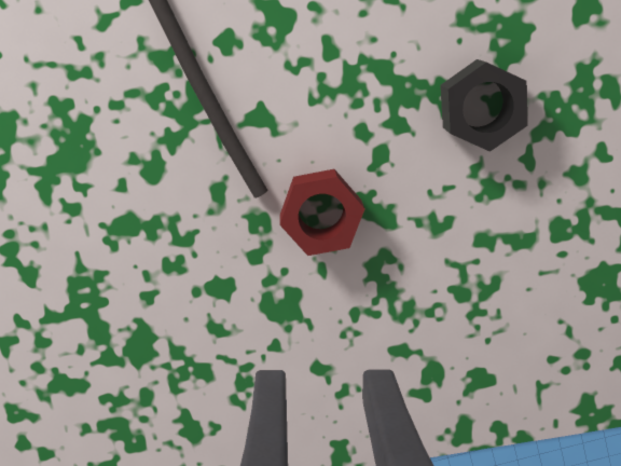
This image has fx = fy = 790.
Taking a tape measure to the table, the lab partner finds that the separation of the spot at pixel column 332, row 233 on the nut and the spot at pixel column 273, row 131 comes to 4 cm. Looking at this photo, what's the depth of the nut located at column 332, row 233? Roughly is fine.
It's 27 cm away.
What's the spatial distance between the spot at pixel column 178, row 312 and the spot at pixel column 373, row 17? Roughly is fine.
It comes to 12 cm.
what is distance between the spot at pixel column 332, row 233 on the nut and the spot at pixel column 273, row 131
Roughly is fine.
4 cm
